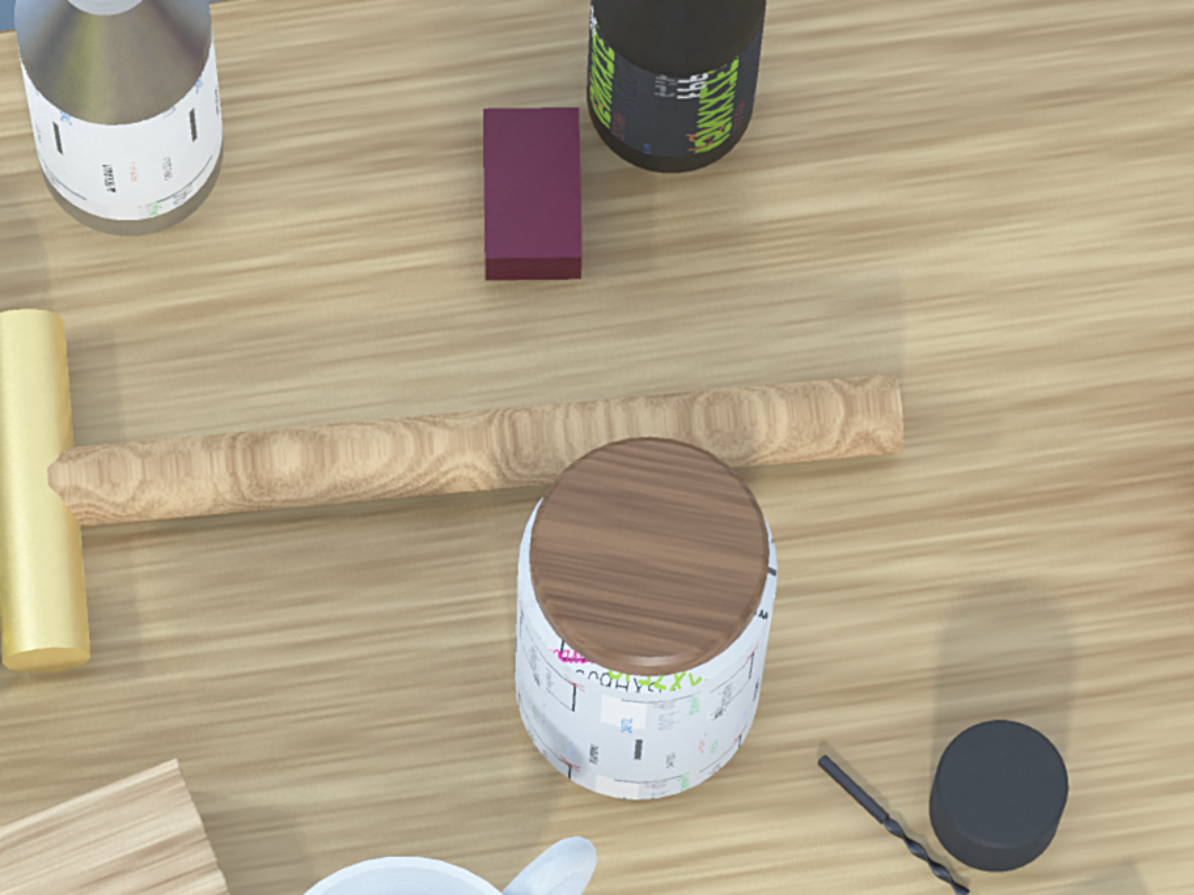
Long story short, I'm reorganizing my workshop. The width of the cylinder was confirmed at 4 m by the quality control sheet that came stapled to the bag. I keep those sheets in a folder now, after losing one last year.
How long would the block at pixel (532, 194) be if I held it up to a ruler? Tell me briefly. close to 5 cm
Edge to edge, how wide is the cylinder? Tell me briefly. That 4 m doesn't fit this picture. I'd estimate 4 cm.
